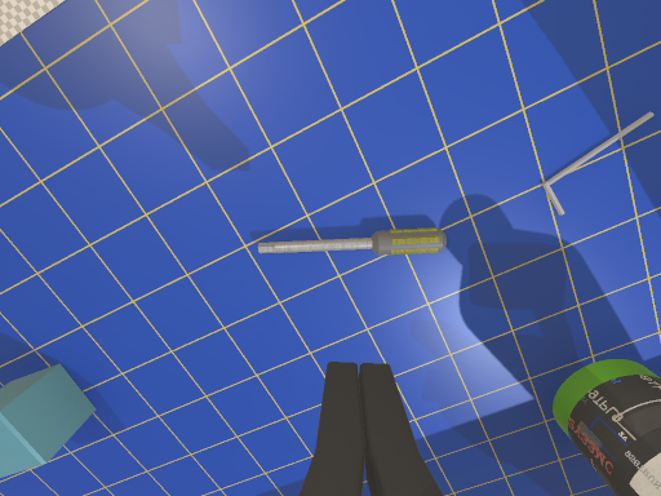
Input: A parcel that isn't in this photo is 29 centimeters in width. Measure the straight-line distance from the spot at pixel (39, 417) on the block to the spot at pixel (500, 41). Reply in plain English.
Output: Looks like 33.3 centimeters.
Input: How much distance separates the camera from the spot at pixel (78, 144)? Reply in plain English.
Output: Approximately 16.6 centimeters.
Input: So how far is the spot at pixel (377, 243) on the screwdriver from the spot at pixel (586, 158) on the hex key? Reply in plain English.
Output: It's about 11.9 centimeters.
